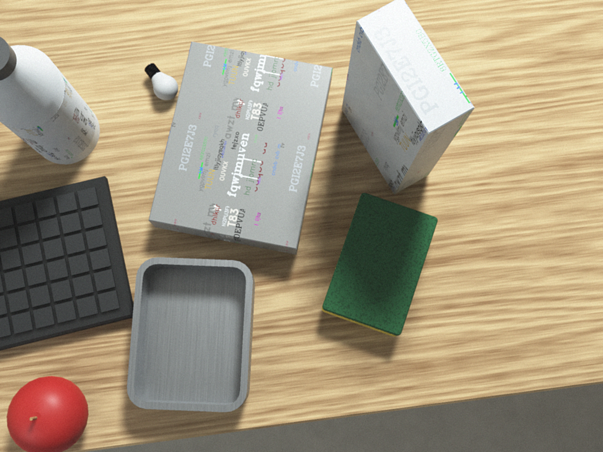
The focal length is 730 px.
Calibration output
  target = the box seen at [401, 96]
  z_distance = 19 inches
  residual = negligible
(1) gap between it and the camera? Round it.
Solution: 19 inches
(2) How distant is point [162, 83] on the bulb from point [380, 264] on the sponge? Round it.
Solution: 10 inches
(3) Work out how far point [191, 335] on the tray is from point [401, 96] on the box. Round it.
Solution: 11 inches
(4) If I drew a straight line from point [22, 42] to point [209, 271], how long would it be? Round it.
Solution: 11 inches
